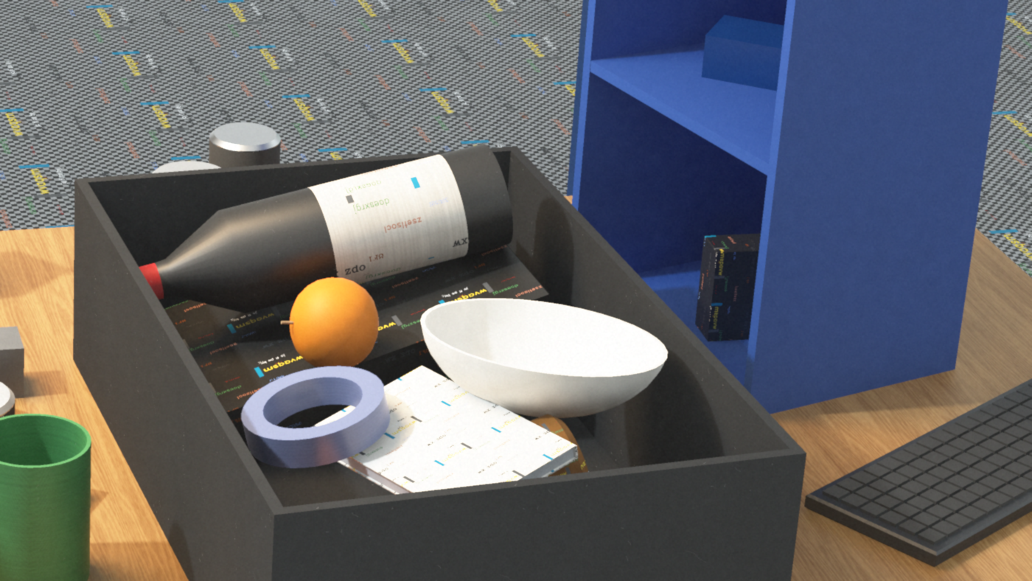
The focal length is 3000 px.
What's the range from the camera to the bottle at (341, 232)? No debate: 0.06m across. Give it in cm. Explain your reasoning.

Physical span = 6.0 cm (given)
Edge pixels: (312, 186), (335, 277)
Apparent span = √((335 - 312)² + (277 - 186)²) = 94 px
Depth = focal length · physical span / apparent span = 3000 · 6.0 / 94 = 191.5 cm
